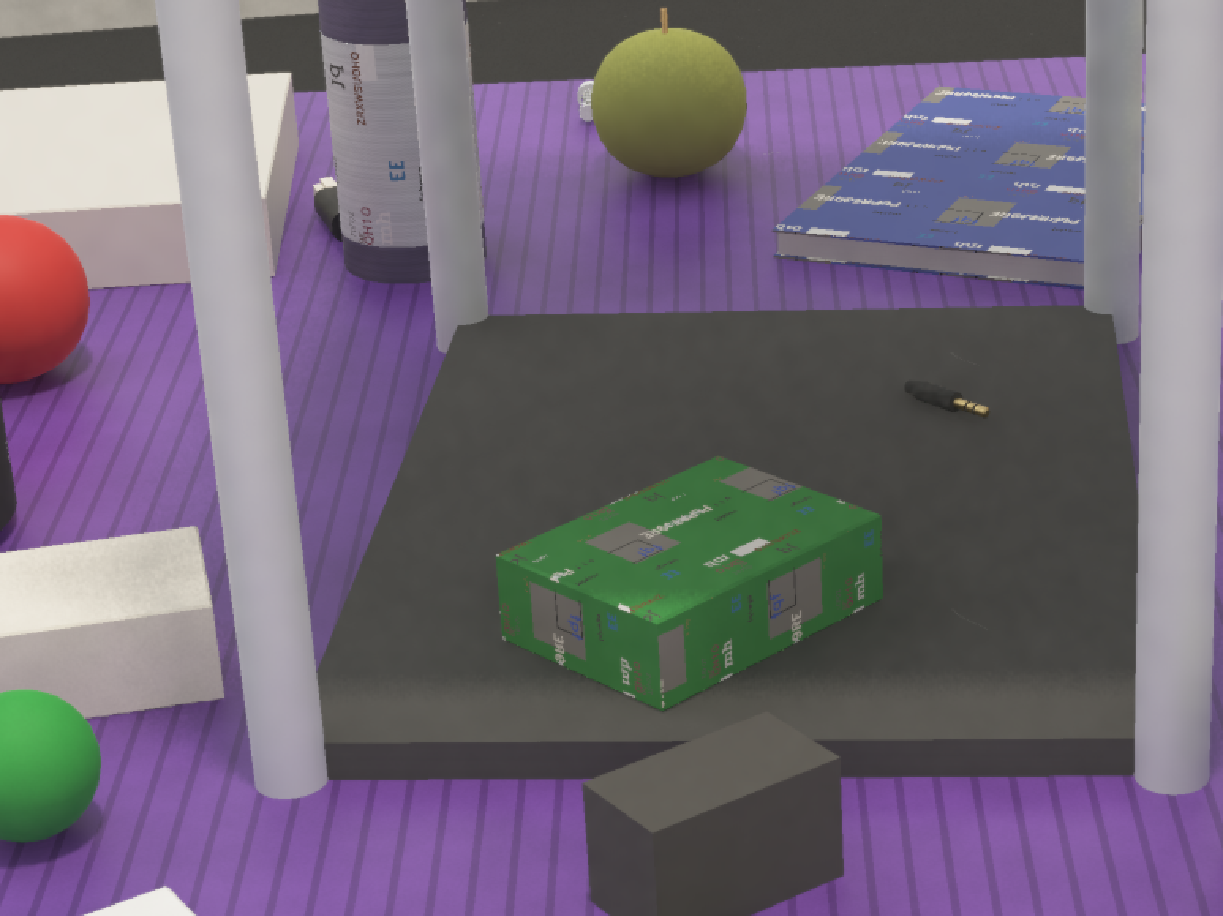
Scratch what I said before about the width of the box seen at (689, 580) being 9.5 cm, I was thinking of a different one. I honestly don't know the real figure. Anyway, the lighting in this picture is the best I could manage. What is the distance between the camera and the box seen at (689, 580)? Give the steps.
Actual size: about 10.2 cm
Edges: (535, 652), (860, 507)
Size in the image = sqrt((860 - 535)^2 + (652 - 507)^2) = 356 px
Focal length: about 2960 px
Distance from the camera = focal length * actual size / size in the image = 2960 * 10.2 / 356 = 84.8 cm
